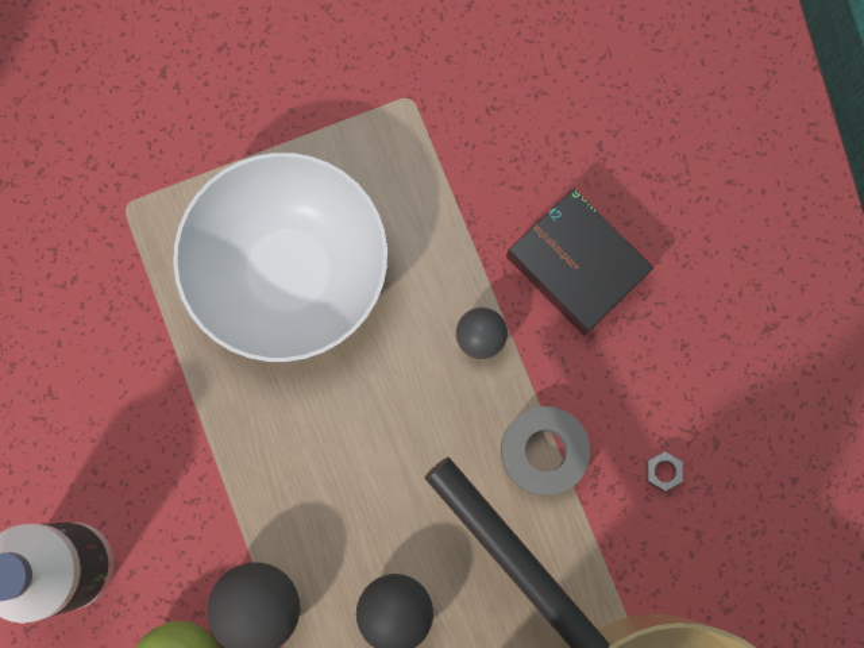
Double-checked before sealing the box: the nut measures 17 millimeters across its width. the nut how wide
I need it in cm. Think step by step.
True span = 1.7 cm, as given
So the width is 1.7 cm.
